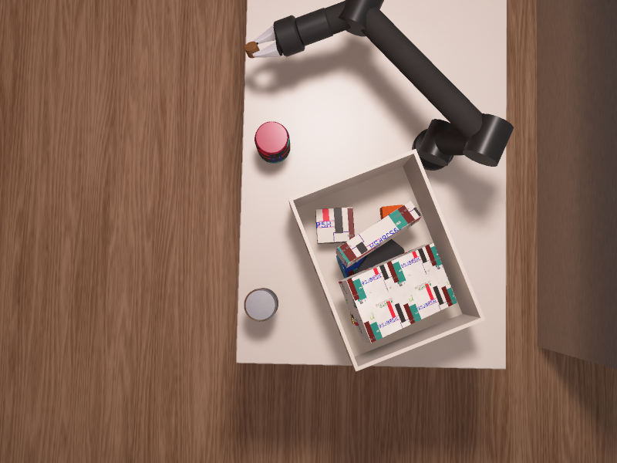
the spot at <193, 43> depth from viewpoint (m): 2.4
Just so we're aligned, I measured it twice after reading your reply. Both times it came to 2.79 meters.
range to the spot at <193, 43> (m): 2.79
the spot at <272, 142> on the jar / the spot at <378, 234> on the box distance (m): 0.37
